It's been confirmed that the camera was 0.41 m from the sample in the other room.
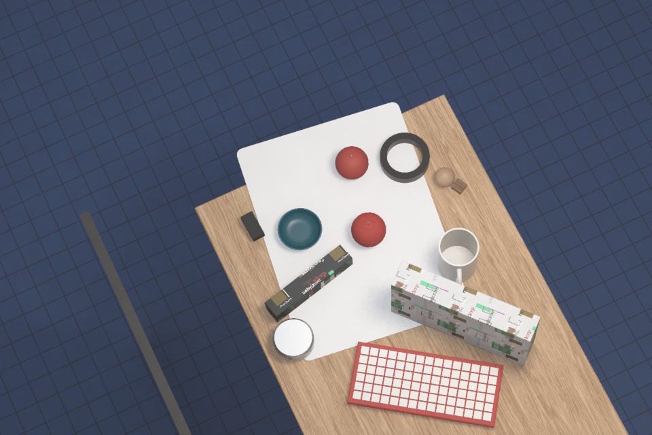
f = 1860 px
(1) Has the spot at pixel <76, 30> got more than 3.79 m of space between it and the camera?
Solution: Yes.
